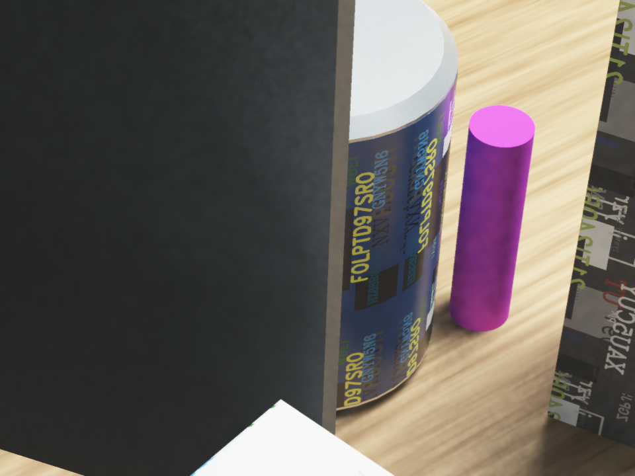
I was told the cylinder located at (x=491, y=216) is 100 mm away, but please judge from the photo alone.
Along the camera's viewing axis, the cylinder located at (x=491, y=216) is 496 mm out.
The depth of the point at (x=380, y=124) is 431 mm.
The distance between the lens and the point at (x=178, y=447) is 333 mm.
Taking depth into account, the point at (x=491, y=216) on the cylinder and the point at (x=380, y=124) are 77 mm apart.
